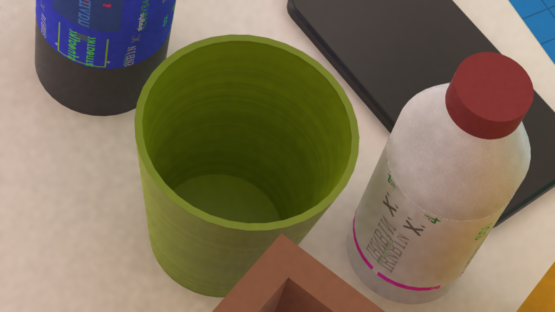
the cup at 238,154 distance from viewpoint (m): 0.63
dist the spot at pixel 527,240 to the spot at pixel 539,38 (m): 0.99
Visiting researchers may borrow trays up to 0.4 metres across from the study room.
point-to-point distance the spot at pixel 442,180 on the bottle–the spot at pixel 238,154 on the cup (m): 0.12
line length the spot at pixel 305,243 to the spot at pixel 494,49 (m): 0.14
